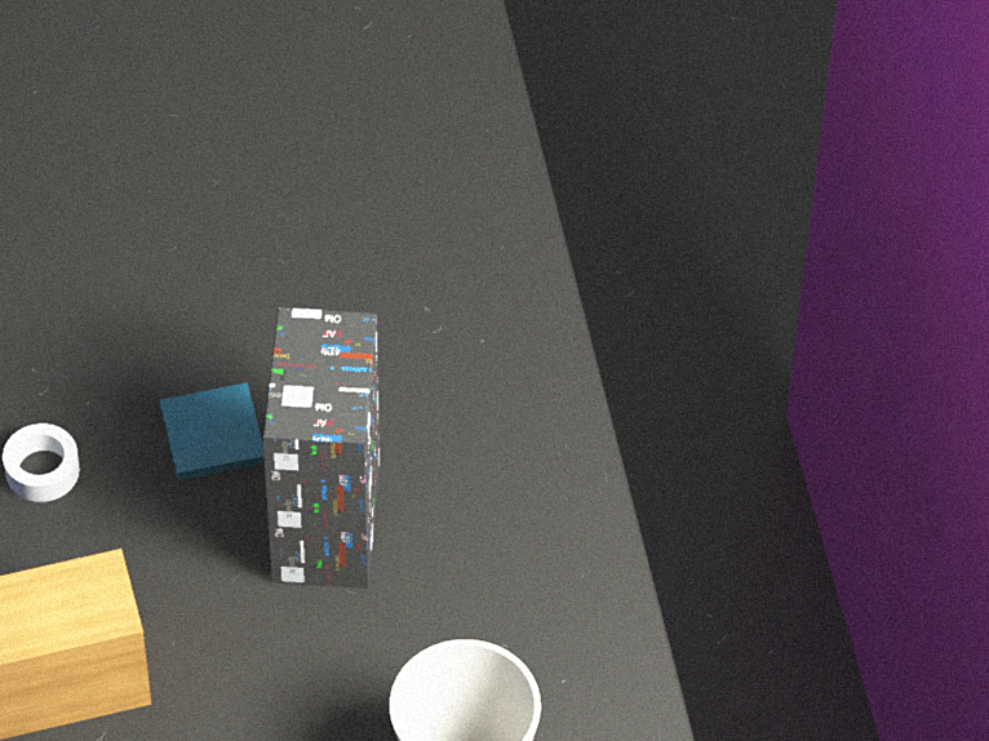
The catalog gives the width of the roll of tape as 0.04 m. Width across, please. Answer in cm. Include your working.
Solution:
Real size = 4.0 cm, as given
No estimate is needed, so the answer is 4.0 cm.
